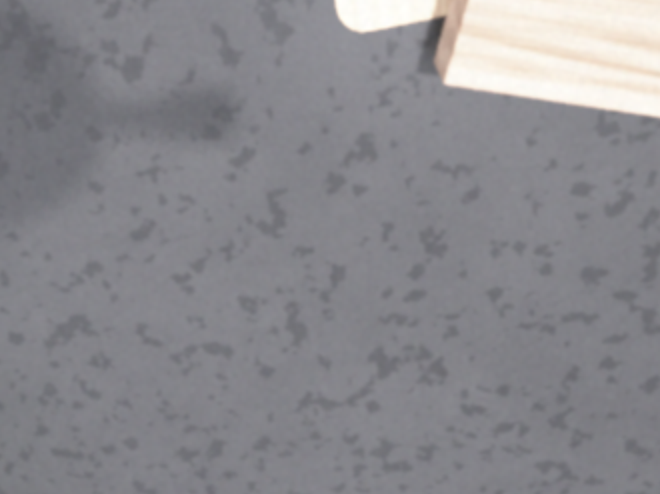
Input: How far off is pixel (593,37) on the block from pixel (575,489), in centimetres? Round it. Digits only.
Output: 29
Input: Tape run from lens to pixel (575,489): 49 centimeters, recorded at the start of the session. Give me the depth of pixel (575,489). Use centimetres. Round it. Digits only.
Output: 49
